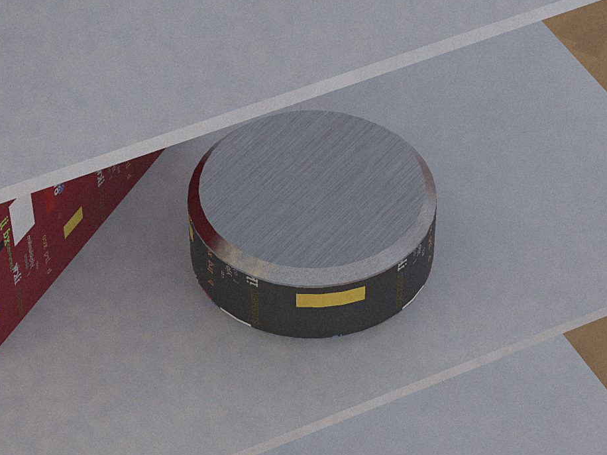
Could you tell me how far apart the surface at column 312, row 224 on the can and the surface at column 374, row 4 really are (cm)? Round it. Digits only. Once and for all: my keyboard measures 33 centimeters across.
12
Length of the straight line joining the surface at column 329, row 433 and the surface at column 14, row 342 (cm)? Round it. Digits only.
20
